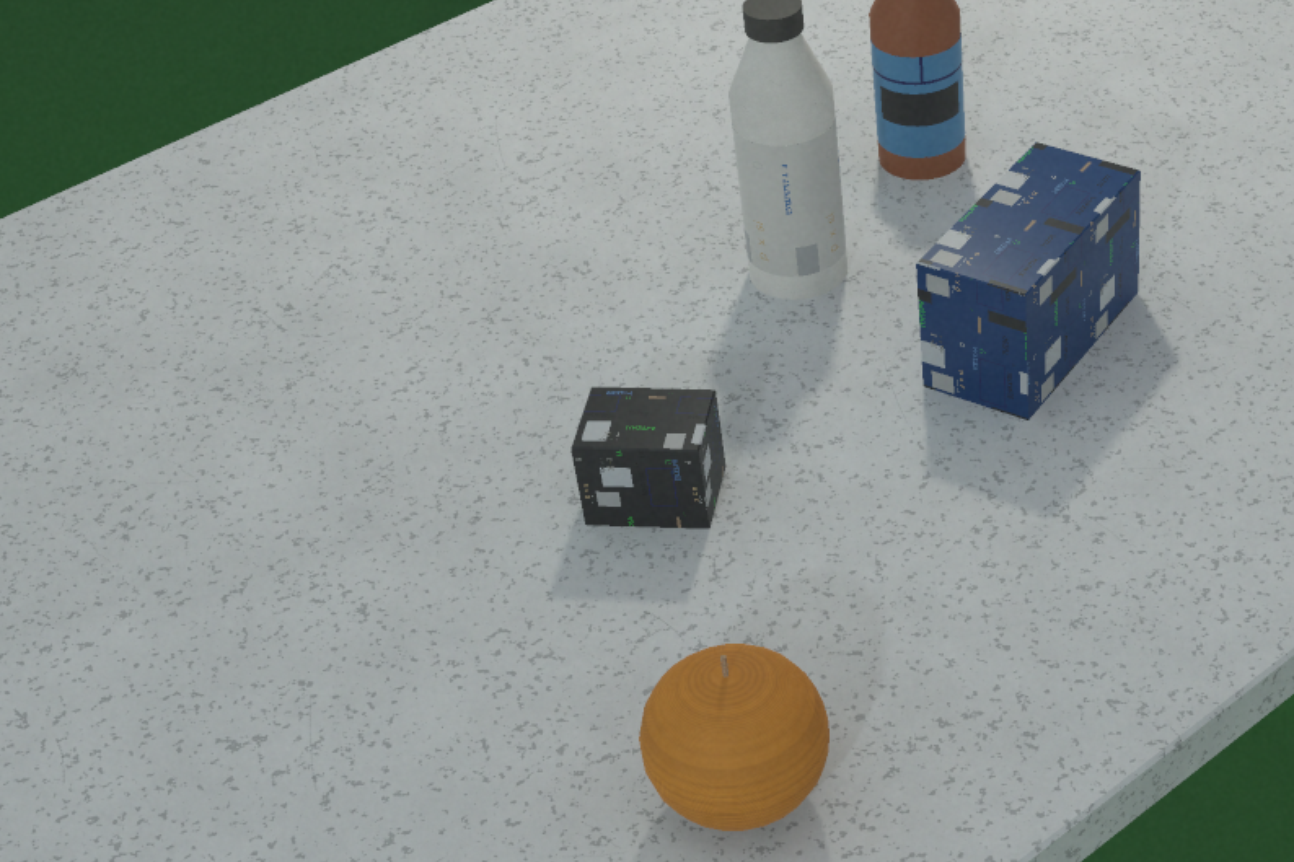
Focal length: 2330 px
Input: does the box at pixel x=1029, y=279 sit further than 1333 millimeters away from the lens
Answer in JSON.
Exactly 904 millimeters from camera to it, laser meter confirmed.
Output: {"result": false}
